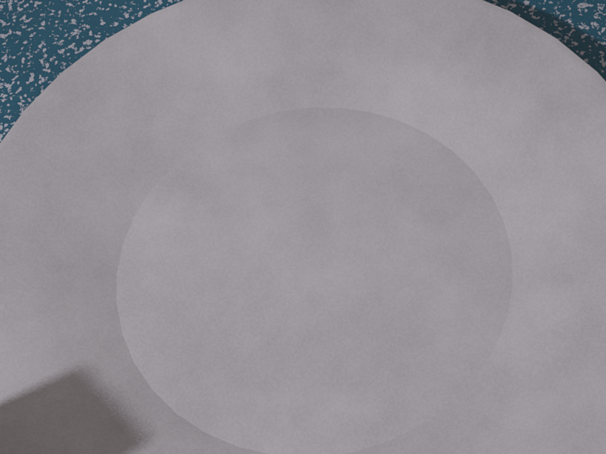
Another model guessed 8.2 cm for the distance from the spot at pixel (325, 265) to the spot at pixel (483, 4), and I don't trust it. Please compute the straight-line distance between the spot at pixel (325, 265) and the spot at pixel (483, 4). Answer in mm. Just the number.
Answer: 109
